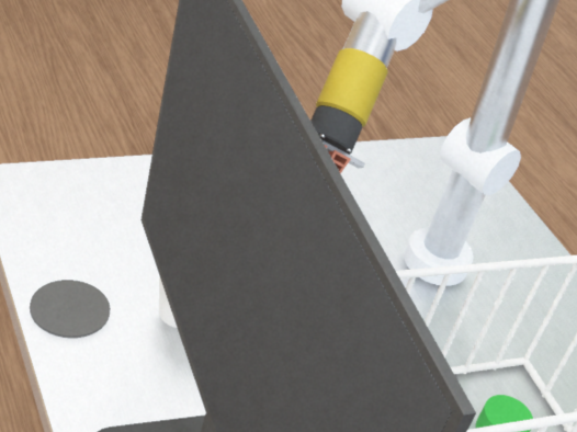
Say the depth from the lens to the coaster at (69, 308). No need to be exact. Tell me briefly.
Looks like 48 in.

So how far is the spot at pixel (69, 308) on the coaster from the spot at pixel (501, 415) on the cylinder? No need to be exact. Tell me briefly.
Somewhere around 21 in.

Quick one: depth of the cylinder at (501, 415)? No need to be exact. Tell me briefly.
I'd estimate 48 in.

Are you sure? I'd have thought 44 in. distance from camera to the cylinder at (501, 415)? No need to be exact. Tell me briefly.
Close to 48 in.

